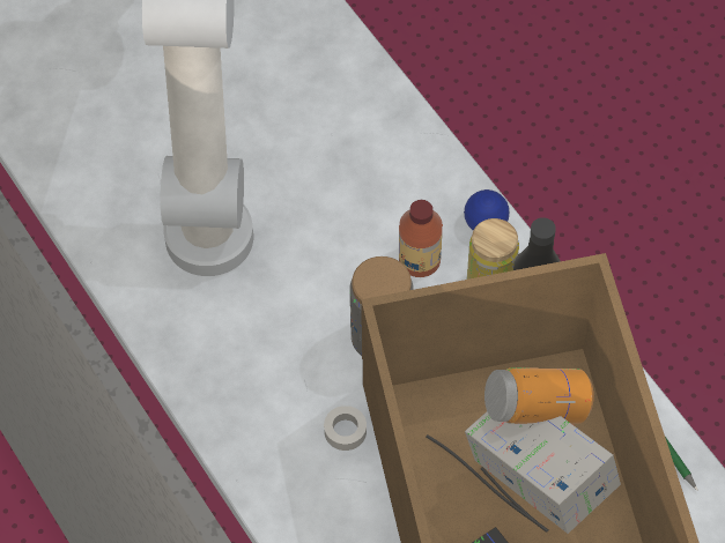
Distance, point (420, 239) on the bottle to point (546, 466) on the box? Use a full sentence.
The Euclidean distance from point (420, 239) on the bottle to point (546, 466) on the box measures 0.4 m.
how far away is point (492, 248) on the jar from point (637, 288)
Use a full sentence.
Measured in 3D, the distance from point (492, 248) on the jar to point (637, 288) is 1 m.
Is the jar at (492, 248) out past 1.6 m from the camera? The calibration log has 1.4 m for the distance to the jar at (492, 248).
no
